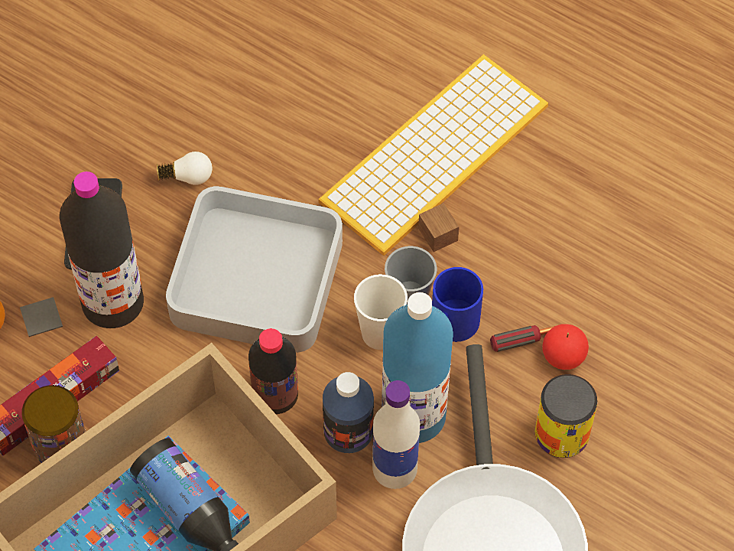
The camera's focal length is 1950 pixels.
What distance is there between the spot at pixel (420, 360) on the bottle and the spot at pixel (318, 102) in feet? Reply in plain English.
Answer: Approximately 2 ft.
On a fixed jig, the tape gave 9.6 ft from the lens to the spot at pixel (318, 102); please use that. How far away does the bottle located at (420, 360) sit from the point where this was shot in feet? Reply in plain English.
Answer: Depth: 8 ft.
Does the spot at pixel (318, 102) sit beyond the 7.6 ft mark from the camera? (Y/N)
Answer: Y.
